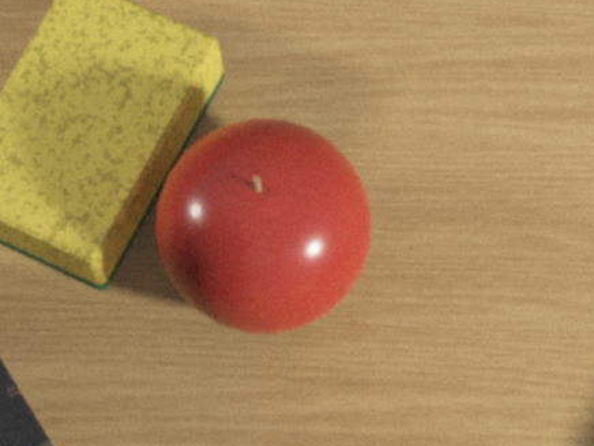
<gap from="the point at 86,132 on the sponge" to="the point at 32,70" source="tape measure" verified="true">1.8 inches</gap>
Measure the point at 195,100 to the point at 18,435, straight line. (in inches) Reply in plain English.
I get 17.7 inches.
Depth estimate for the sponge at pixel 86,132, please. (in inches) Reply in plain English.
Depth: 53.4 inches.
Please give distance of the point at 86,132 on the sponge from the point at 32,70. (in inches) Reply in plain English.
1.8 inches, going by the figure you gave.
